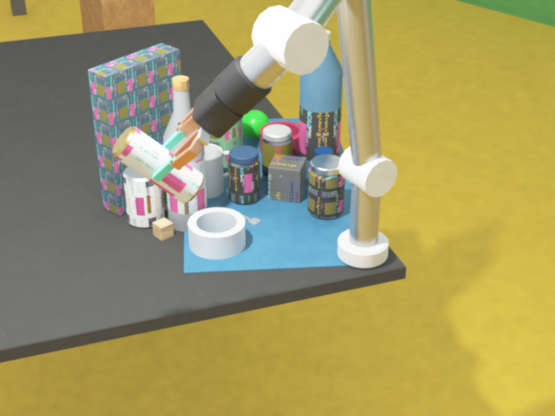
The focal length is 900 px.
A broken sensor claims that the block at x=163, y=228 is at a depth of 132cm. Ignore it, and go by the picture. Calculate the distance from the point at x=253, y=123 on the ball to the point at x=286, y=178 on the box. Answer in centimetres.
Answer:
27cm
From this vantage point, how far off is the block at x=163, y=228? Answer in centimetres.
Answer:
171cm
